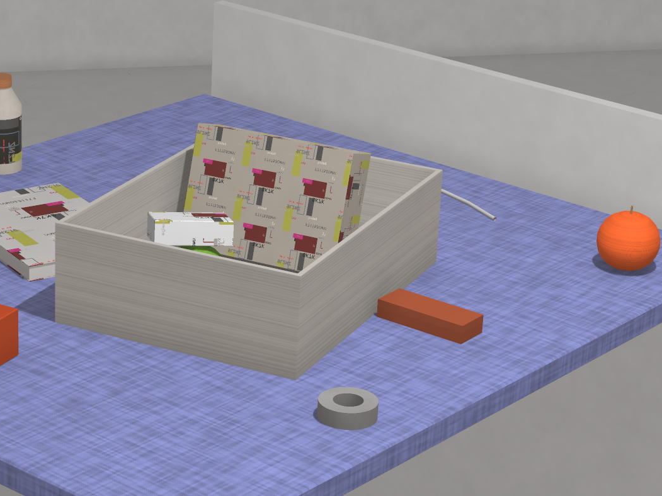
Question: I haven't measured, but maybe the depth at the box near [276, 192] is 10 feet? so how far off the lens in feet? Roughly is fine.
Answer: 8 feet.

